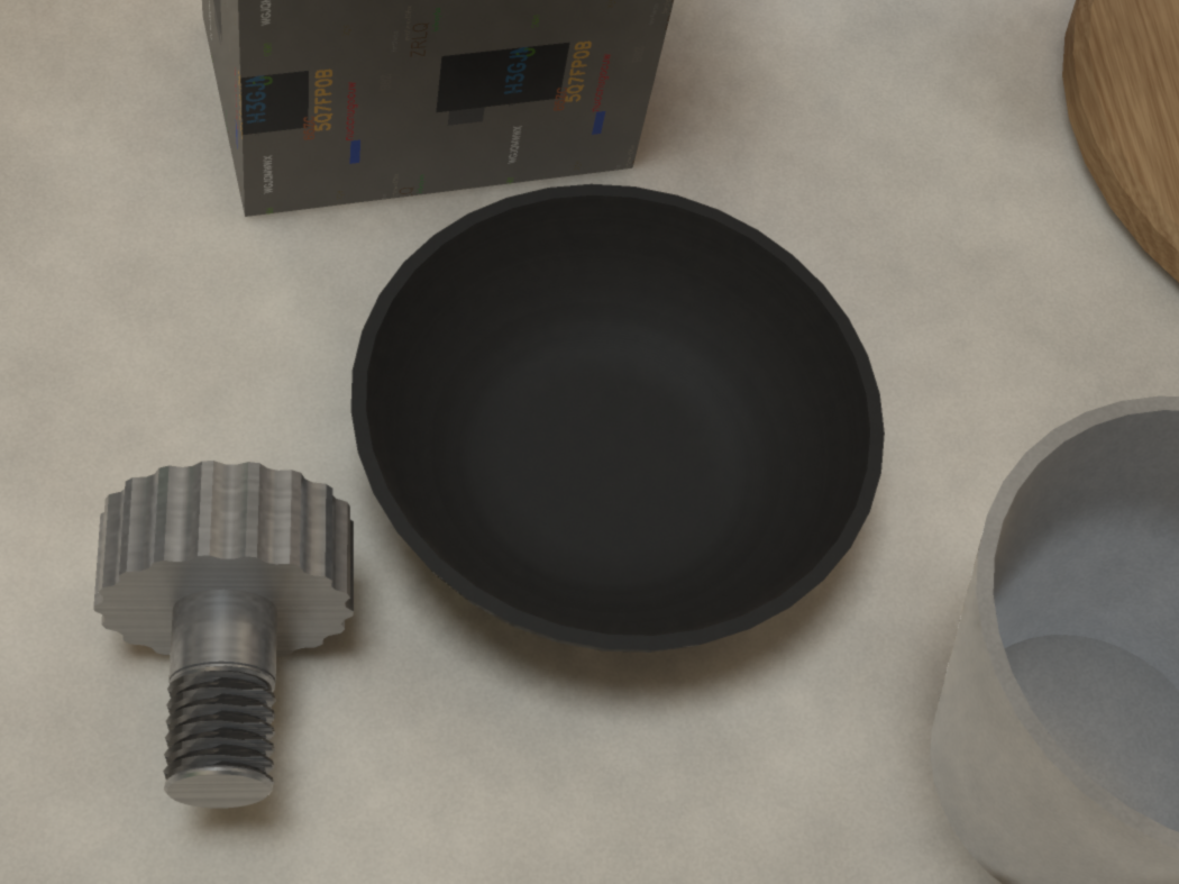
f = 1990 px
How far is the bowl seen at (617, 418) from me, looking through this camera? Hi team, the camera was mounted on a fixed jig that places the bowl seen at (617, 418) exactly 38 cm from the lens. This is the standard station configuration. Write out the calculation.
Depth = 38.0 cm, as given
So the depth is 38.0 cm.
